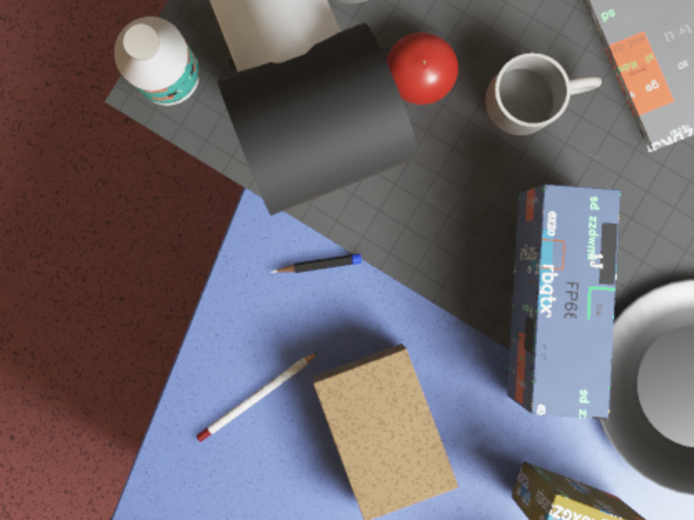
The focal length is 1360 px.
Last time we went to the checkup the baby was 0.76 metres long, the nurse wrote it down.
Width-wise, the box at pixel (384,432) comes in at 0.09 metres.
